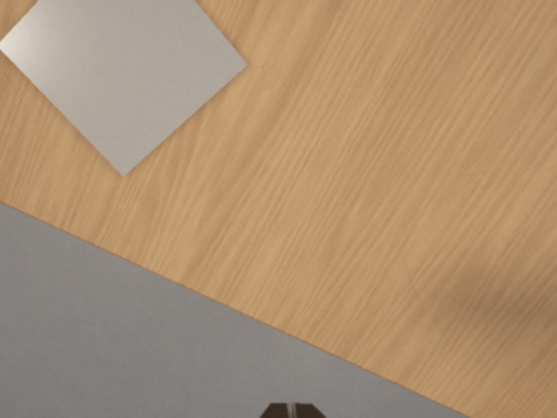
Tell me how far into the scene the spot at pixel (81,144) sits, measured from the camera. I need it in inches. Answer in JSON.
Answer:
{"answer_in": 7.9}
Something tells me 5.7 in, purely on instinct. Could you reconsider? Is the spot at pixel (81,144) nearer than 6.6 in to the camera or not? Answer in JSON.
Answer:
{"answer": false}
